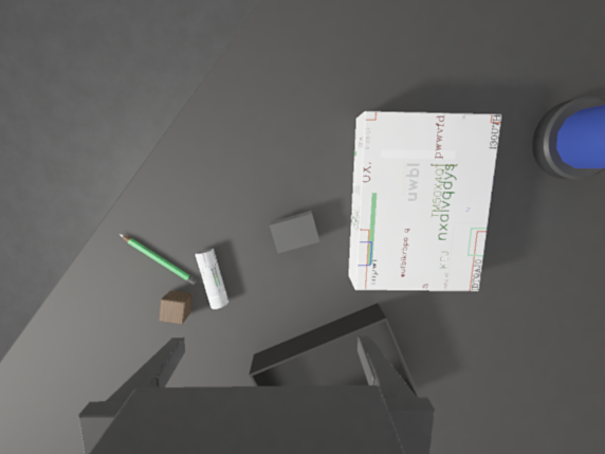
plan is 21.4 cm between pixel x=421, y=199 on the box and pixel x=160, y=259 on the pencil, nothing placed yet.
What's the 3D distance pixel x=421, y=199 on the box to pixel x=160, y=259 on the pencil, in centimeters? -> 31.1 cm
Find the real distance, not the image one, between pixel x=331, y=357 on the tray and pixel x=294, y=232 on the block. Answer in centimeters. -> 18 cm
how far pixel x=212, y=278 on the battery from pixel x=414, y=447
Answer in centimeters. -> 30.9 cm
